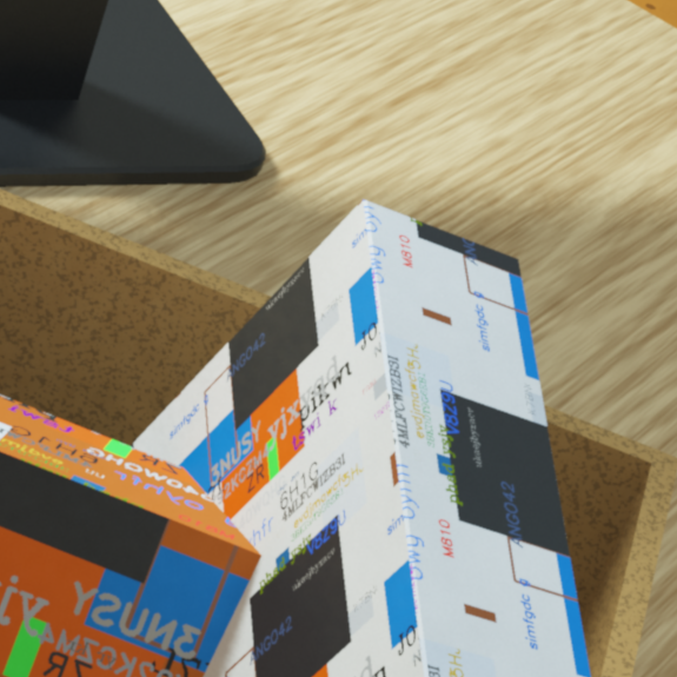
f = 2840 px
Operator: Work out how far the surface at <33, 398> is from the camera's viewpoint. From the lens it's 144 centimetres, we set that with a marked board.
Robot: 144 centimetres
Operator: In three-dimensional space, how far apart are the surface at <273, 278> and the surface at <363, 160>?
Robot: 18 centimetres
